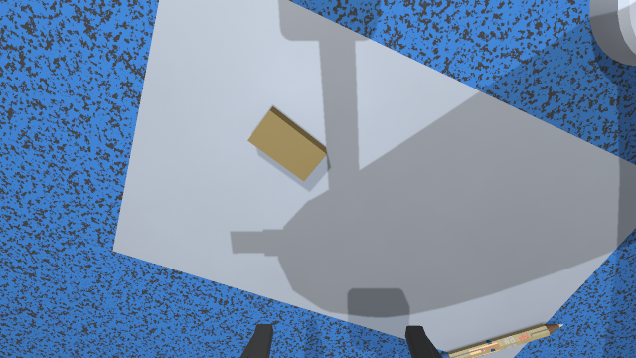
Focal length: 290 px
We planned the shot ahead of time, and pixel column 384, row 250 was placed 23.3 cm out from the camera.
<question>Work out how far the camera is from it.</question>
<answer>23.3 cm</answer>
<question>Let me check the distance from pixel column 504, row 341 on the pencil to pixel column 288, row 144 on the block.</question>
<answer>26.3 cm</answer>
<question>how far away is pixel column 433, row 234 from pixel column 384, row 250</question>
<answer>4 cm</answer>
